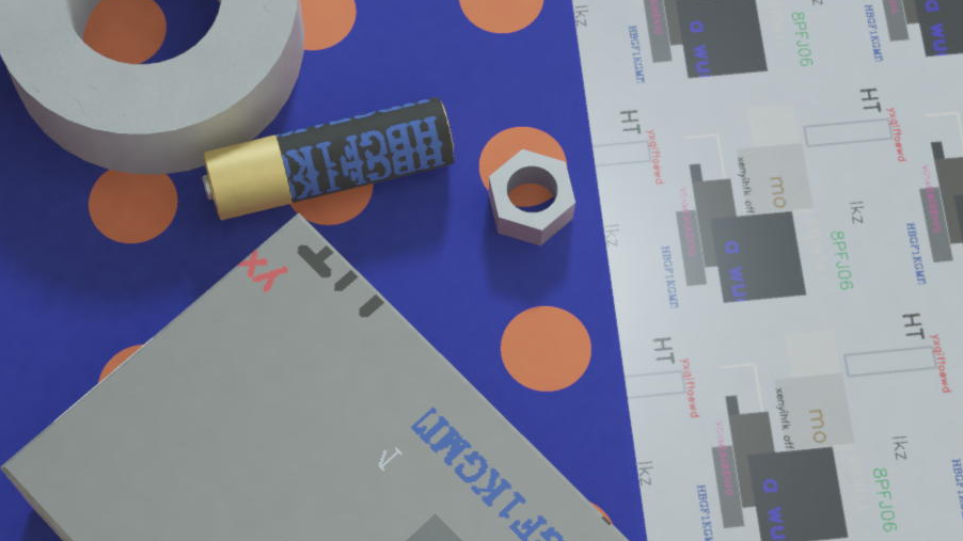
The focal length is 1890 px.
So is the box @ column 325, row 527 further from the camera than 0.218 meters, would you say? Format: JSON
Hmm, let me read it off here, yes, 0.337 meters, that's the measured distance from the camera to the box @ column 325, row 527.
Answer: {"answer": true}
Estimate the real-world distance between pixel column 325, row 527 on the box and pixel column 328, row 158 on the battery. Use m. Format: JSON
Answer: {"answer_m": 0.081}
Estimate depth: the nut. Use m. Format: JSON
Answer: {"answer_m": 0.384}
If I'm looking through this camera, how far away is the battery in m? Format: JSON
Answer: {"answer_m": 0.375}
